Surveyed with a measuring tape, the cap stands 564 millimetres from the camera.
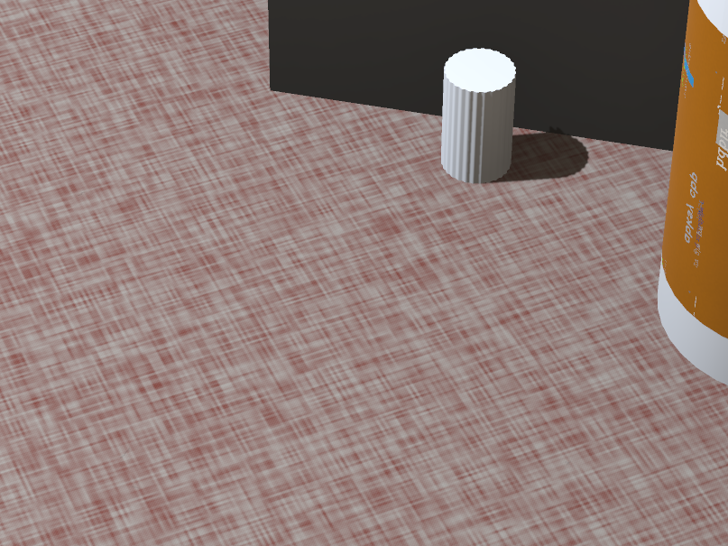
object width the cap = 16 millimetres
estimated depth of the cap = 564 millimetres
